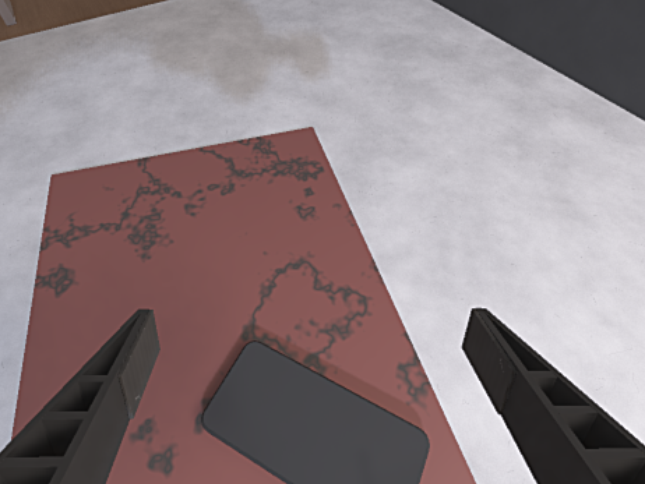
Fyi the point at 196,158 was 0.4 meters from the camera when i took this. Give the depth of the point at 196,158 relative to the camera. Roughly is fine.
0.4 meters
